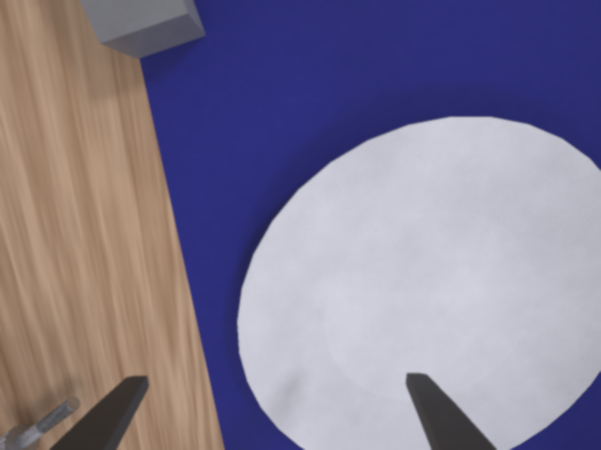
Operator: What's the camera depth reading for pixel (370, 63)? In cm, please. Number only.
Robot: 15.9
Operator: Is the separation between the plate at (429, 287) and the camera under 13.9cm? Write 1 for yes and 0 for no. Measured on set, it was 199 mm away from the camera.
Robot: 0
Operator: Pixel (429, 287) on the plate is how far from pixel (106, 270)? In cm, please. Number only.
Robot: 17.7
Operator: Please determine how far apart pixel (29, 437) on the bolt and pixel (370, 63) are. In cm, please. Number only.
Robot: 27
